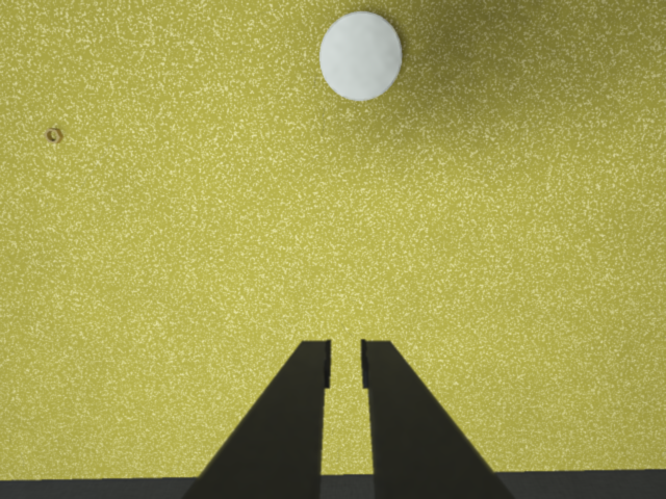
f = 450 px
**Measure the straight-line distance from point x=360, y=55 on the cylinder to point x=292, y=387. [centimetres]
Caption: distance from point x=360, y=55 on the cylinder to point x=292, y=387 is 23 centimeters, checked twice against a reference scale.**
23

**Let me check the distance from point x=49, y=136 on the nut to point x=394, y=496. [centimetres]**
34

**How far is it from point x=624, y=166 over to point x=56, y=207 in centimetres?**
40.8

